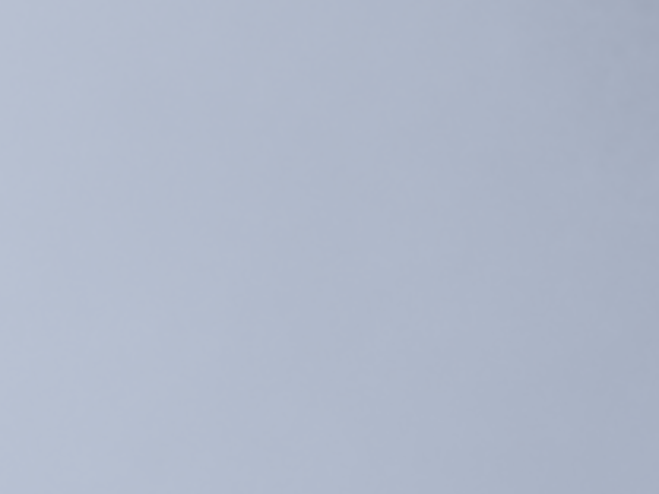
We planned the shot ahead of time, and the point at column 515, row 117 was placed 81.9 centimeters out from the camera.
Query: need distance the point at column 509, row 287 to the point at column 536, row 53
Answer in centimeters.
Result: 3.4
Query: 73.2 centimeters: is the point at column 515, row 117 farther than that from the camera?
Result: yep
